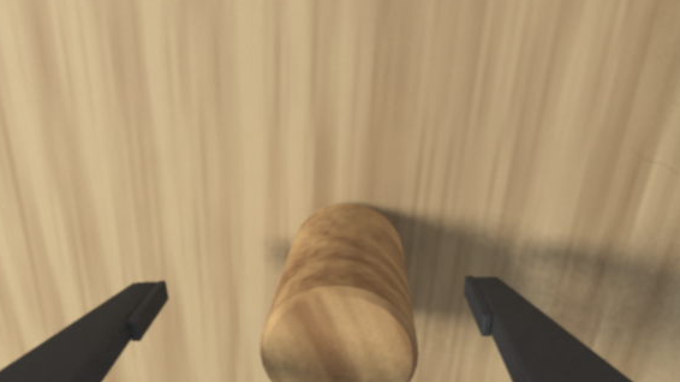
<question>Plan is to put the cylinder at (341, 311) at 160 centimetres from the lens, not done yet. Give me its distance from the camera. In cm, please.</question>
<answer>Approximately 9.2 centimetres.</answer>
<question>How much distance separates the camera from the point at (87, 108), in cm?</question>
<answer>Approximately 12.9 centimetres.</answer>
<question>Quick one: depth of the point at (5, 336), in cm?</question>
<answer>Approximately 16 centimetres.</answer>
